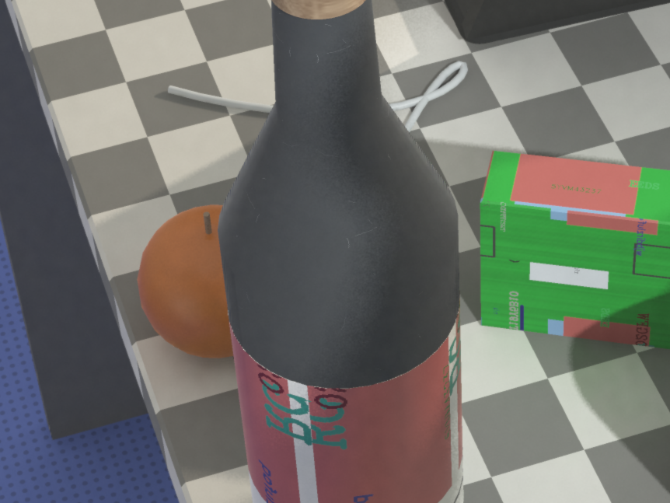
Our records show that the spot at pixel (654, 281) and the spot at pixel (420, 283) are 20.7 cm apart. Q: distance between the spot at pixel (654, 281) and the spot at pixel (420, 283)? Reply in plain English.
20.7 cm, as you mentioned.
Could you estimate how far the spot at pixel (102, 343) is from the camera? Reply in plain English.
167.9 cm from the camera.
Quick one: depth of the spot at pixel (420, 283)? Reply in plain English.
The depth is 67.5 cm.
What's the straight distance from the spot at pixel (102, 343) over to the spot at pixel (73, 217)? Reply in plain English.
Straight line: 13.4 cm.
